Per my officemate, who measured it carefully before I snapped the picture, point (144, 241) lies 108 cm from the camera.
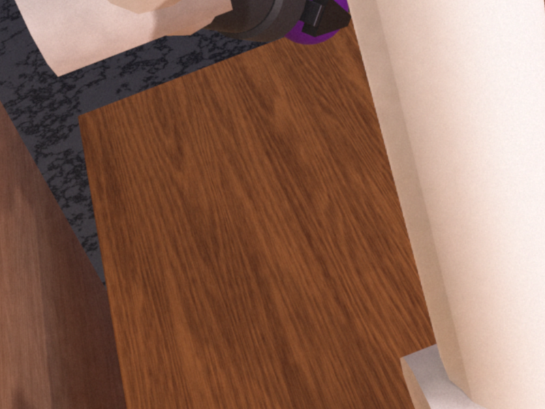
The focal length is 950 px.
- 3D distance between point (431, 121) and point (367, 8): 5.7 cm
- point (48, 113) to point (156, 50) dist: 36.9 cm
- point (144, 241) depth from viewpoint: 108 cm
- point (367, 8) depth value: 39.1 cm
